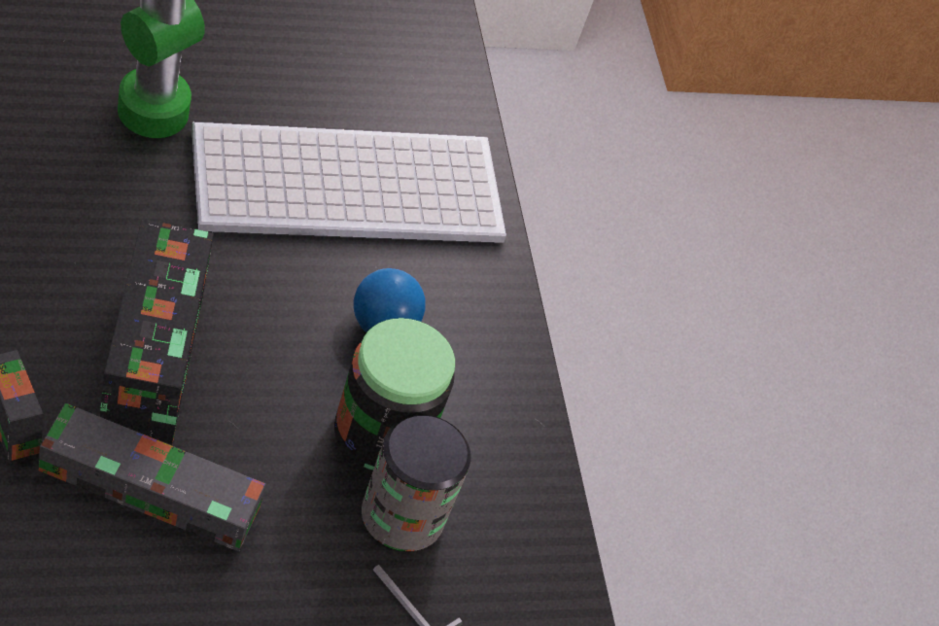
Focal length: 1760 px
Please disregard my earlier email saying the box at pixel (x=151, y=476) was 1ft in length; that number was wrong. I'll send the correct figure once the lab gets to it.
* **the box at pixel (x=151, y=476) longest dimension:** 0.6ft
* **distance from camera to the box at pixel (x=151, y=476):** 4.8ft
